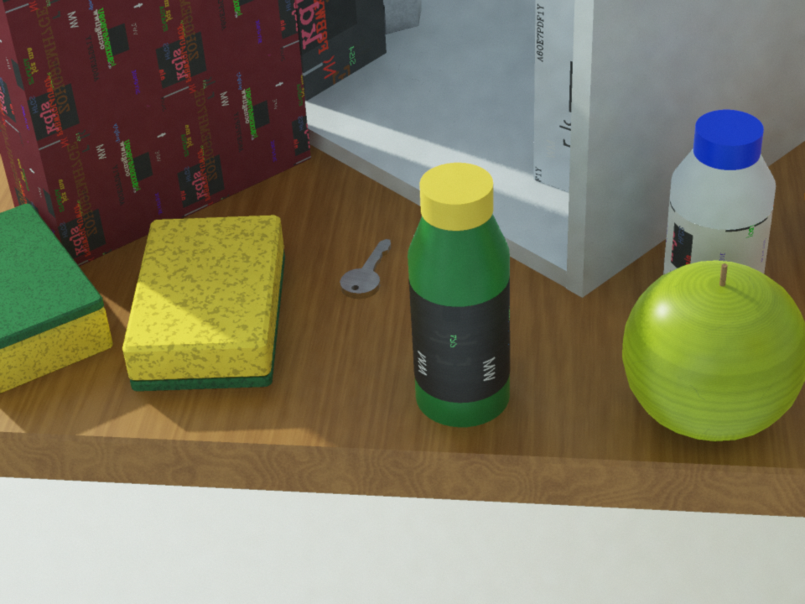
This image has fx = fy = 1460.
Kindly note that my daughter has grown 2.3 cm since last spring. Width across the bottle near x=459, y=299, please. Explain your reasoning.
Depth ≈ 61.9 cm
Opposite edges: (409, 294), (509, 294)
Span in pixels = 509 − 409 = 100 px
Real span = depth × span in pixels / focal length = 61.9 × 100 / 1460 = 4.2 cm
